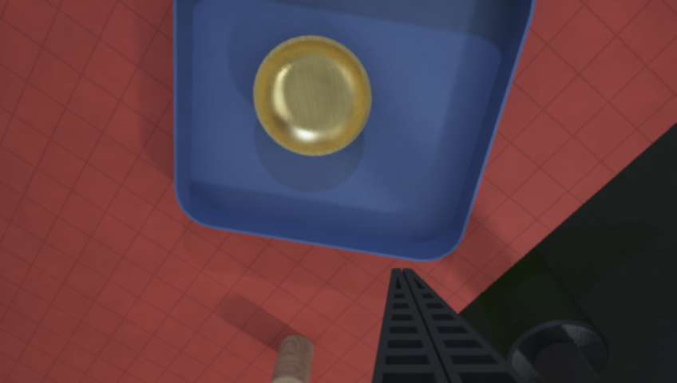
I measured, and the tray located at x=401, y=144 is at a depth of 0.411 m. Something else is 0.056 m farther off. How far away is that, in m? 0.467 m
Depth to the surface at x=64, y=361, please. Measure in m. 0.559 m
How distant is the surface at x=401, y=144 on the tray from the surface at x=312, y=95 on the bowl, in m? 0.103 m
